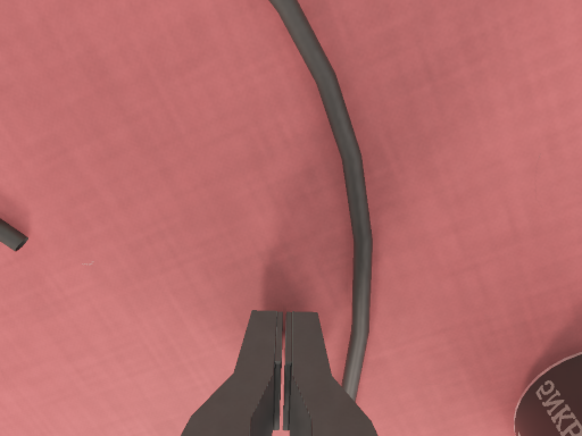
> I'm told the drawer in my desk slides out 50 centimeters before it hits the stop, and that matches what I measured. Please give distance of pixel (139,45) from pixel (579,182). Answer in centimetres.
12.1 centimeters.
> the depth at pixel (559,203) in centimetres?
12.5 centimeters.
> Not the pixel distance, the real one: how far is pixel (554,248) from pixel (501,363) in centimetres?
4.1 centimeters.
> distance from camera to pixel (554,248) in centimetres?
13 centimeters.
